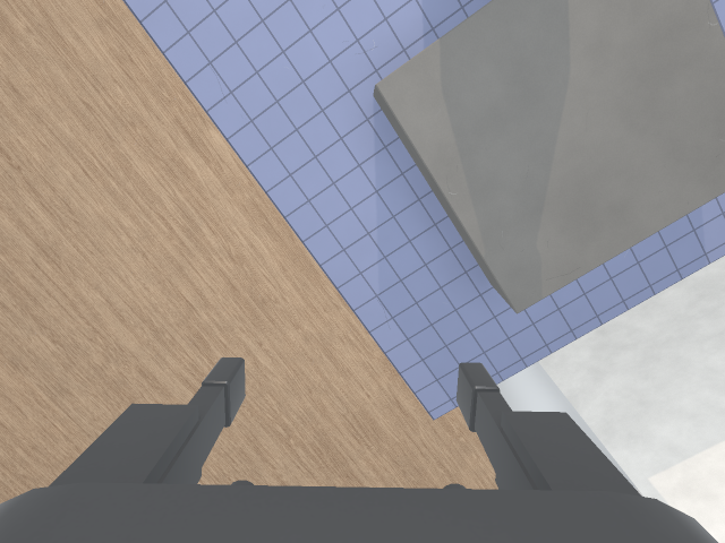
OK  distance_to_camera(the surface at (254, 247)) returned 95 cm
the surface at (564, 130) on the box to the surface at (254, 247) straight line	82.2 cm
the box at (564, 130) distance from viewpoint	19.4 cm
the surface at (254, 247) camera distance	95 cm
